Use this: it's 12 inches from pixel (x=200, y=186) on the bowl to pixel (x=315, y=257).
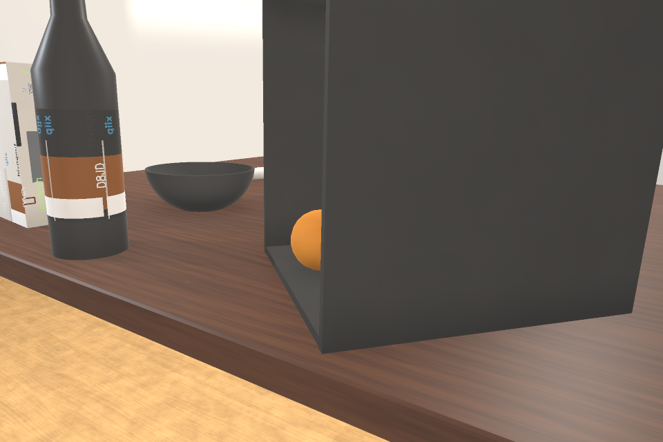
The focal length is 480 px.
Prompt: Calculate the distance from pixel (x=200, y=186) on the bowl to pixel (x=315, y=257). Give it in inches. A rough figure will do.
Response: 12 inches

